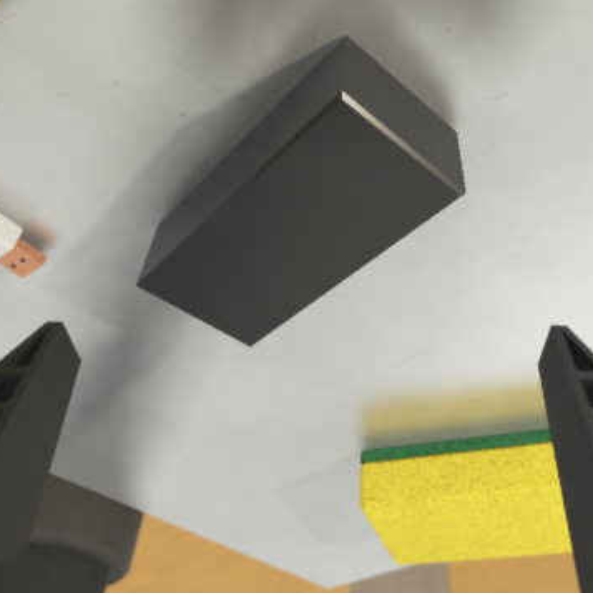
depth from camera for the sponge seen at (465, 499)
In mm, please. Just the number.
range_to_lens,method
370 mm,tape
370
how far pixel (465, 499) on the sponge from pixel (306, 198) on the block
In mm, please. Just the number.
234
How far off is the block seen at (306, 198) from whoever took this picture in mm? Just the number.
212
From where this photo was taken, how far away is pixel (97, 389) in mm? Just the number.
383
